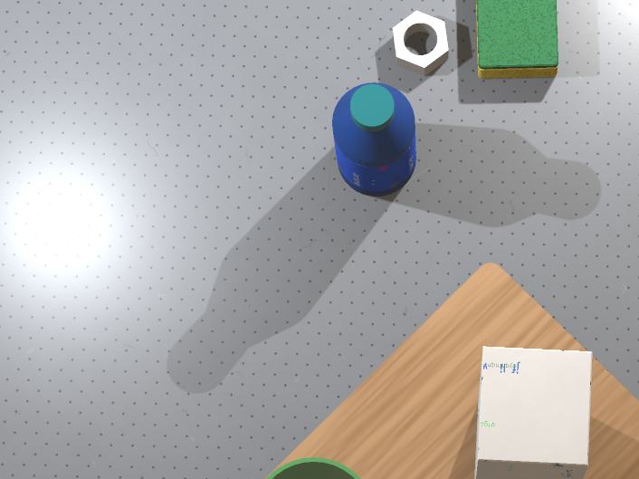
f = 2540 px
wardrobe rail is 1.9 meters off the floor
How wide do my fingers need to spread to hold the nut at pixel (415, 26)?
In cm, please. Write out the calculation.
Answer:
Depth ≈ 185.9 cm
Edges: (395, 47), (446, 39)
Size in the image = √((446 - 395)² + (47 - 39)²) = 52 px
Actual size = depth × size in the image / focal length = 185.9 × 52 / 2540 = 3.8 cm
